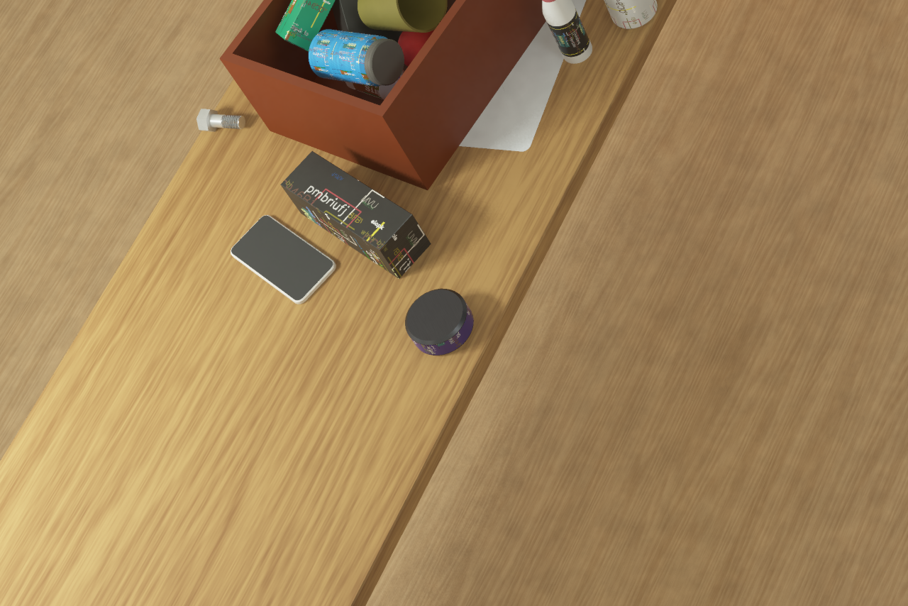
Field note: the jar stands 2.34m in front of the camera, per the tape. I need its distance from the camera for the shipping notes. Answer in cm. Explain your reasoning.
Distance from the camera = 234.0 cm (given)
Answer: 234.0 cm
